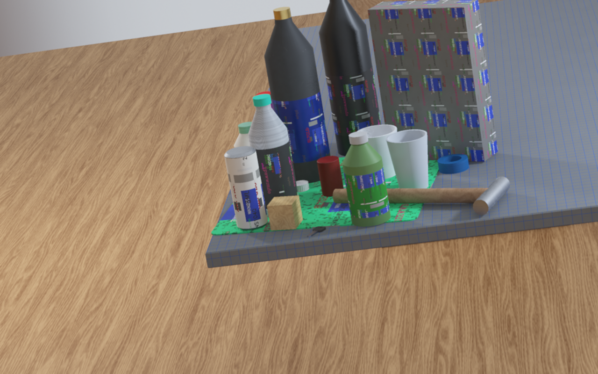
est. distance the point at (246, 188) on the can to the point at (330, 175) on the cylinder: 0.2m
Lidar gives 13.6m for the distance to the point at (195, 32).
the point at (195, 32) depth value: 13.6m
